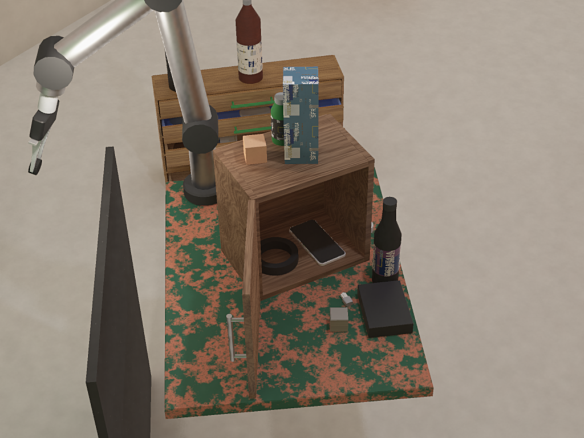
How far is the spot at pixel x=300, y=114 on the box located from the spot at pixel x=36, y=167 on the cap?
It comes to 0.74 meters.

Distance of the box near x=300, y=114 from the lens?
It's roughly 1.99 meters from the lens.

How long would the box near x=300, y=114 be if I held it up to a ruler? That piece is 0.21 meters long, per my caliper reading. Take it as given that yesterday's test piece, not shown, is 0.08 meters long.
It's 0.21 meters, as stated.

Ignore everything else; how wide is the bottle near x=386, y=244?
0.06 meters

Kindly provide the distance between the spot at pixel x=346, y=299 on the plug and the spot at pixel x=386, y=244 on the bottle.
Straight line: 0.16 meters.

